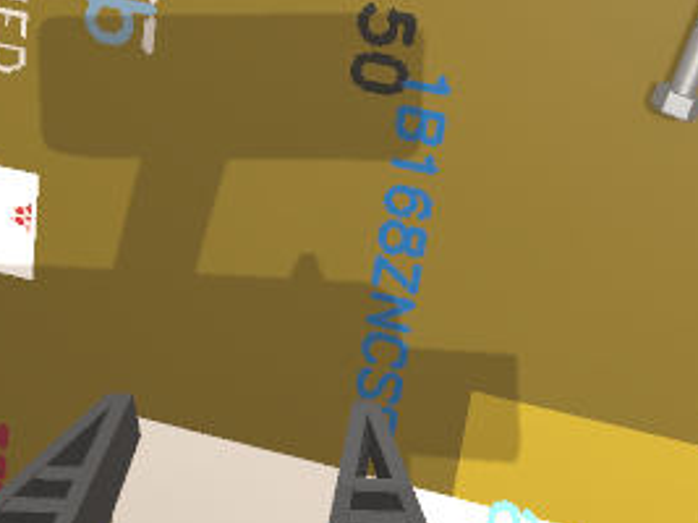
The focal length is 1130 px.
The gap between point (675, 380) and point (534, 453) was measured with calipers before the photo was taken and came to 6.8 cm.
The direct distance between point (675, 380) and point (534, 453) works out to 6.8 cm.
